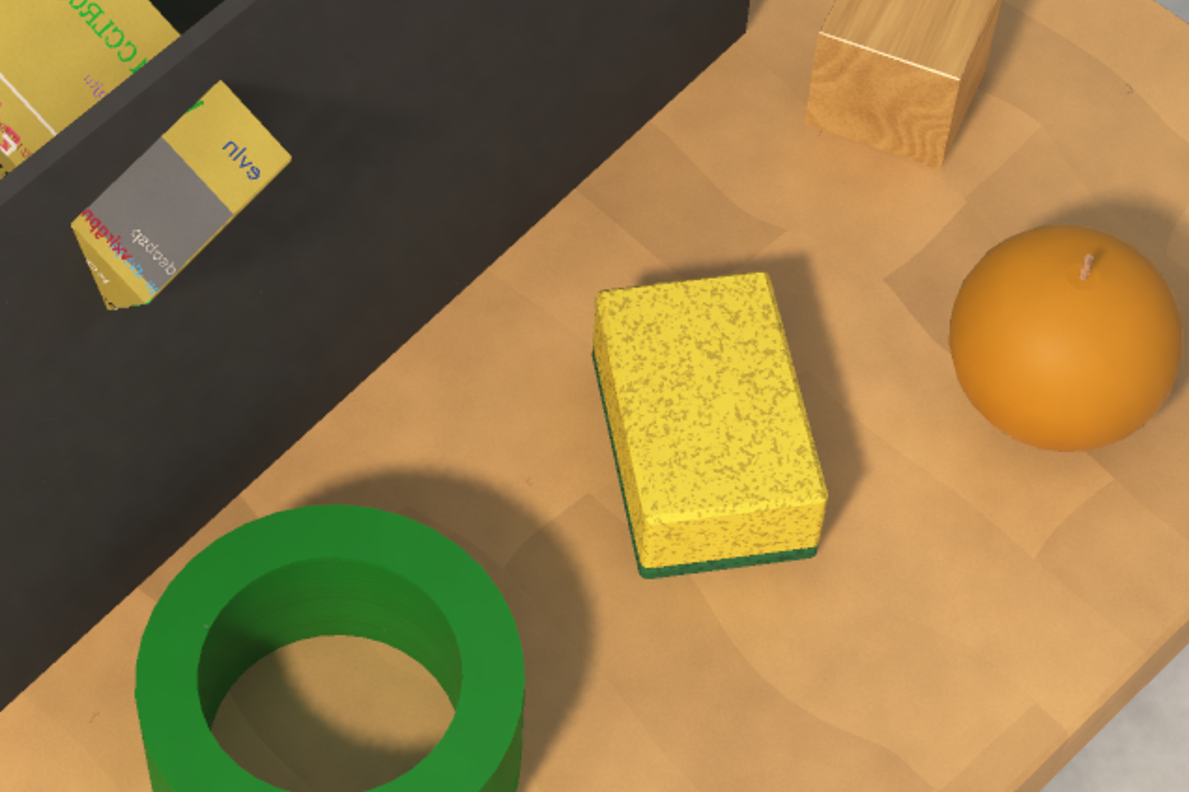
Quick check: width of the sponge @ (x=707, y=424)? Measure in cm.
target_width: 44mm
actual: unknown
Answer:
6.1
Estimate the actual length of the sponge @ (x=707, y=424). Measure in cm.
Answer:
9.3
